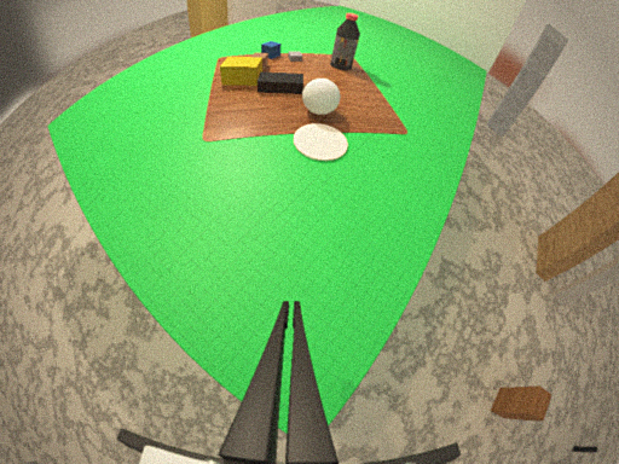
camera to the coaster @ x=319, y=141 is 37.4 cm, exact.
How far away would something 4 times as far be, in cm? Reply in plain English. Going by the figure you gave, it's 149.6 cm.
